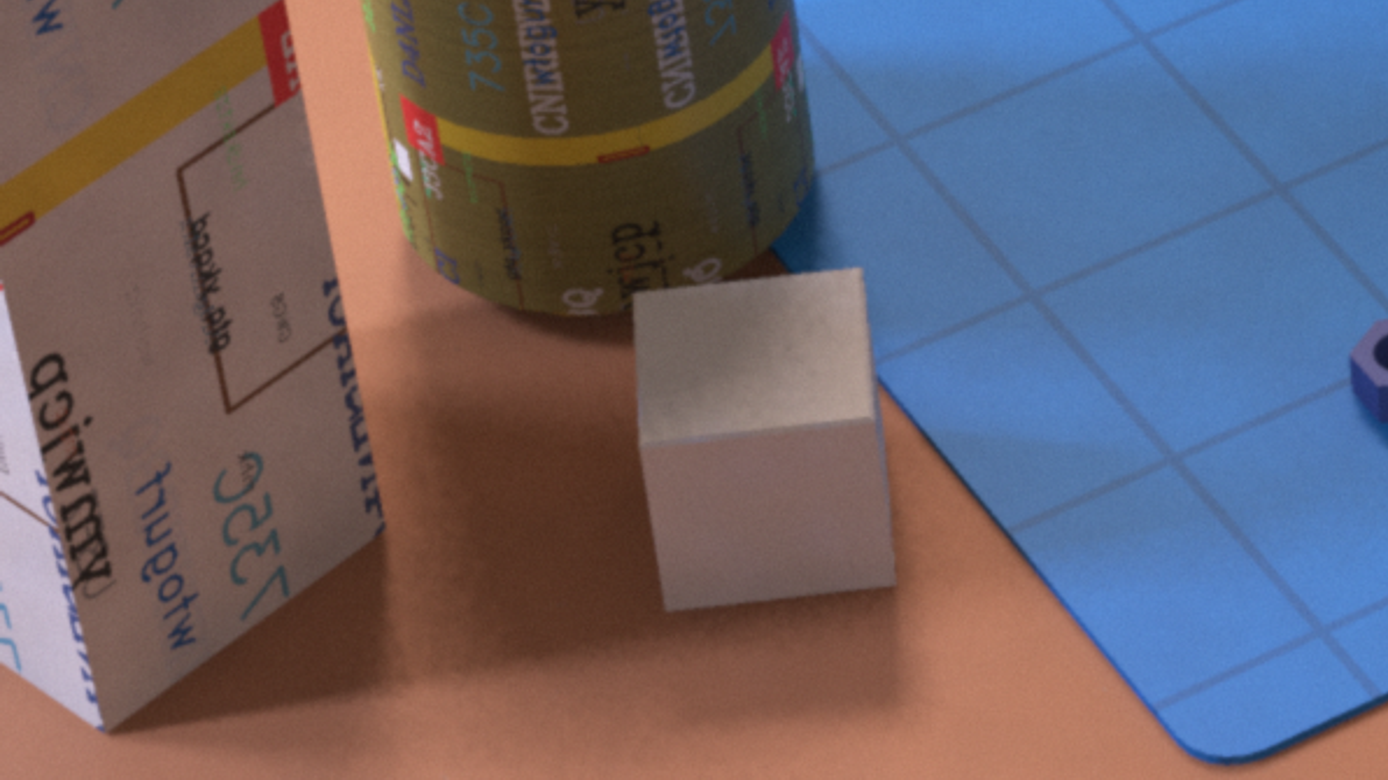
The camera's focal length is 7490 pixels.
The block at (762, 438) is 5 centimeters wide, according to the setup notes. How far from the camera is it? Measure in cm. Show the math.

Real size ≈ 5.0 cm, as given
Edge pixels: (640, 453), (881, 426)
Size in pixels = √((881 − 640)² + (453 − 426)²) = 243 px
Distance from the camera = focal length × real size / size in pixels = 7490 × 5.0 / 243 = 154.1 cm
